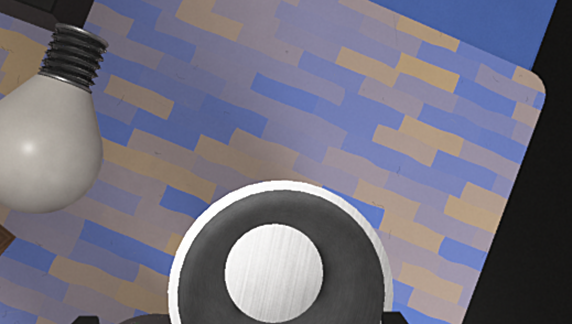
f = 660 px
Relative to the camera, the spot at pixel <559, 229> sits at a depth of 127.6 cm.
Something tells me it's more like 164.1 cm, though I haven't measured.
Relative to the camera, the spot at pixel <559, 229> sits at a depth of 127.6 cm.
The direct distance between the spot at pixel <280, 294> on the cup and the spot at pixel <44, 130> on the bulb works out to 13.6 cm.
